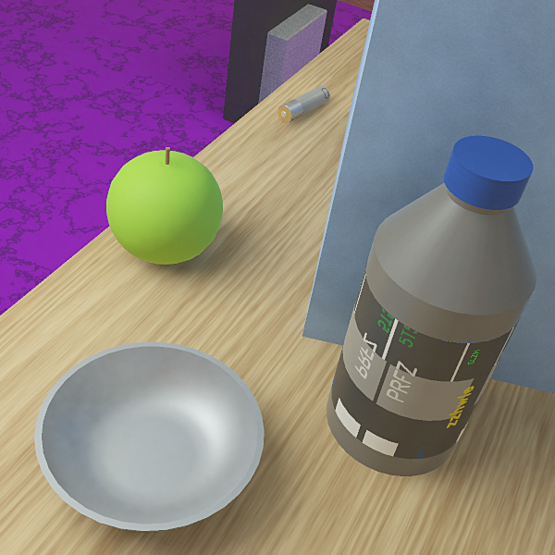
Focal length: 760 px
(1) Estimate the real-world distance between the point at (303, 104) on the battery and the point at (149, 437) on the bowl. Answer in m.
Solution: Somewhere around 0.326 m.
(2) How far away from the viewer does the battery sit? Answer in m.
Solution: About 0.596 m.
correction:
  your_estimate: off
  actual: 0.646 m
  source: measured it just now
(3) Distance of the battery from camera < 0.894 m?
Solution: Yes
